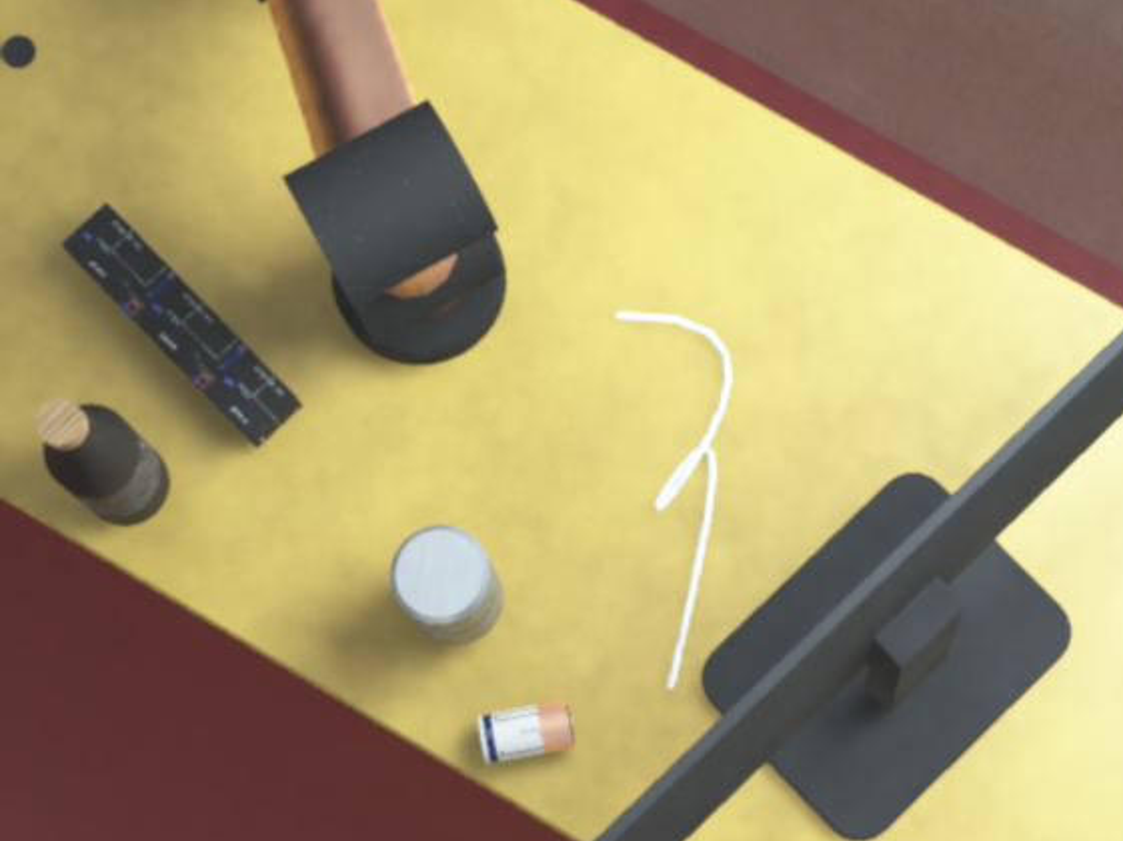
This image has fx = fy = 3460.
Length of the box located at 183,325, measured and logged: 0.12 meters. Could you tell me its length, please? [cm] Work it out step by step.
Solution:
Actual span = 12.0 cm (from the question)
So the length is 12.0 cm.
